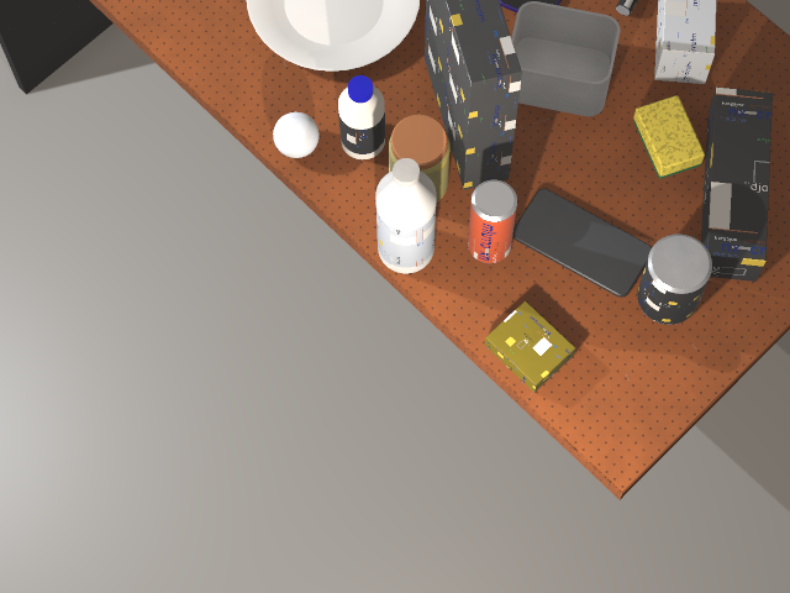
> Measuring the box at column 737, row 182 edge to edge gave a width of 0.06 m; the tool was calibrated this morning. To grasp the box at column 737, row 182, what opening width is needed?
0.06 m
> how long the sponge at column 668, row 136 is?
~0.07 m
